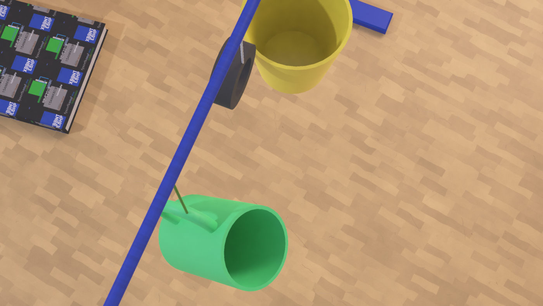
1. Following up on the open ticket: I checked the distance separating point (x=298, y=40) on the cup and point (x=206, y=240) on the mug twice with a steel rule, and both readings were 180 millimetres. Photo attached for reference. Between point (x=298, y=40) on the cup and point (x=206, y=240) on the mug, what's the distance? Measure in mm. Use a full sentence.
Measured in 3D, the distance from point (x=298, y=40) on the cup to point (x=206, y=240) on the mug is 180 millimetres.
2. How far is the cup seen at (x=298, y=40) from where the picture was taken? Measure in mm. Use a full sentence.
The distance from the camera to the cup seen at (x=298, y=40) is 556 millimetres.
